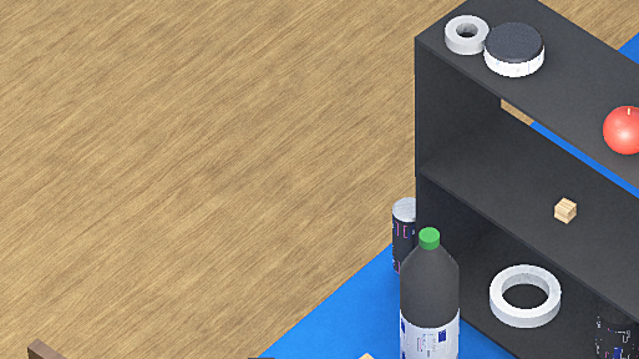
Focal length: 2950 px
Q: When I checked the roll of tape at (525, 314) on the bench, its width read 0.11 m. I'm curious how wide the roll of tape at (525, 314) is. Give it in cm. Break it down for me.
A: Actual size = 11.0 cm (from the question)
So the width is 11.0 cm.
